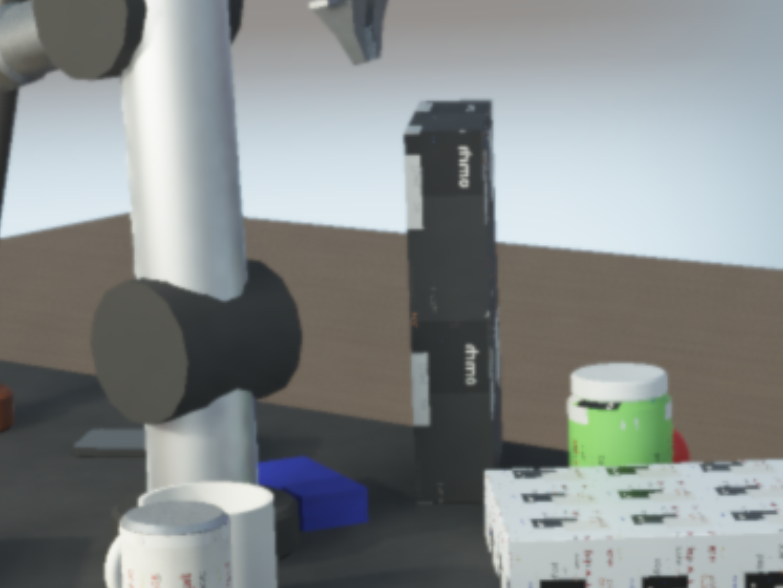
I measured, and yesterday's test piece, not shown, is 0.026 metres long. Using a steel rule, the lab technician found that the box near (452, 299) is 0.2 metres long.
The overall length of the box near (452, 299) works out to 0.2 metres.
